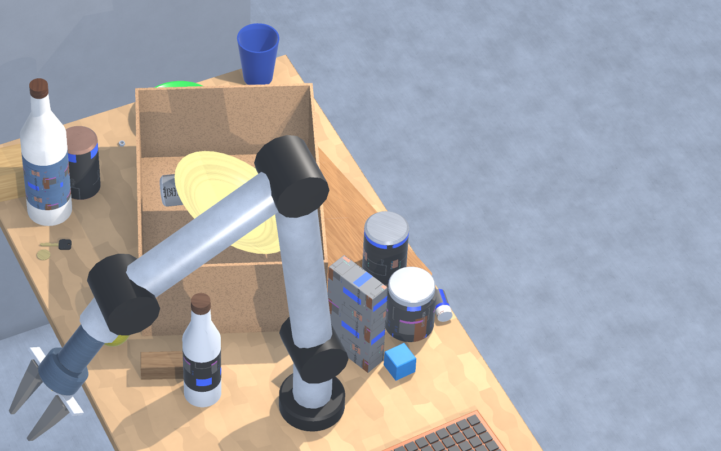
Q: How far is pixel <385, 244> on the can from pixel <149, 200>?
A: Around 1.5 ft
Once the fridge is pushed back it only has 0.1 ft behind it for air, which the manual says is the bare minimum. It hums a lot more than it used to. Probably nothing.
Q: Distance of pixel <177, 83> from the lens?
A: Around 14.3 ft
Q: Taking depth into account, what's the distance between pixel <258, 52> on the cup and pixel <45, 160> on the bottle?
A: Around 1.6 ft
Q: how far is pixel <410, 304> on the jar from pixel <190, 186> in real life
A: Around 1.3 ft
